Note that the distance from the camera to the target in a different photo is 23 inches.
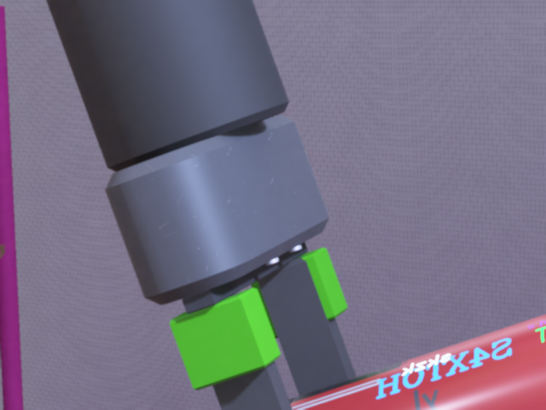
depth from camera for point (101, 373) 213.1 inches
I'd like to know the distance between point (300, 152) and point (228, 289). 4.2 inches
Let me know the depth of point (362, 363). 191.3 inches
